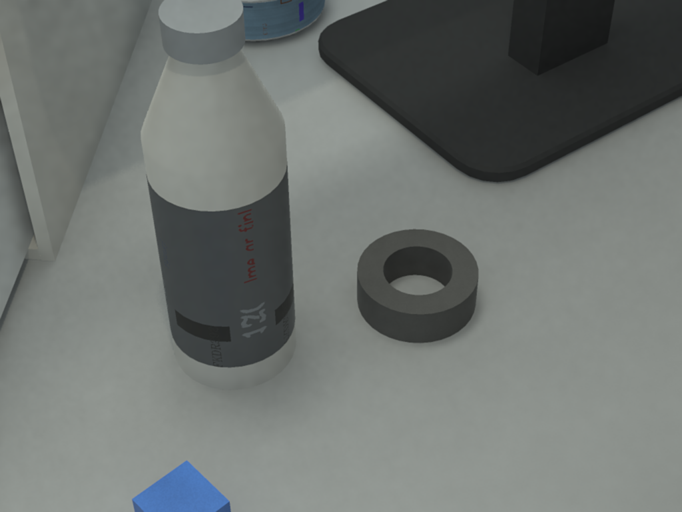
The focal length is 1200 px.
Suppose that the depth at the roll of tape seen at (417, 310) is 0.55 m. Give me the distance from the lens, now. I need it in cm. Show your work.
Depth = 55.0 cm, as given
No estimate is needed, so the answer is 55.0 cm.
